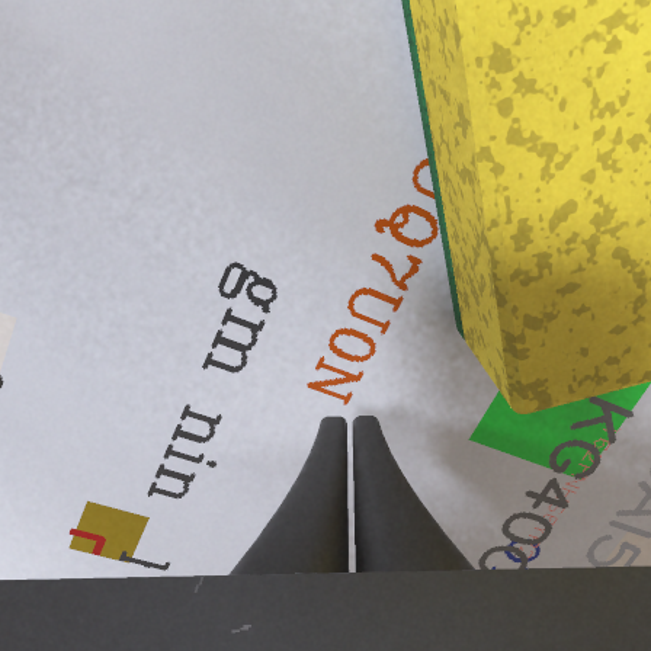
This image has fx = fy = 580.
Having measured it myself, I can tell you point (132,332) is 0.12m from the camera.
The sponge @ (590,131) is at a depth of 0.077m.
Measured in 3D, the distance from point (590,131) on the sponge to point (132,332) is 0.091m.
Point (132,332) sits 0.12m from the camera.
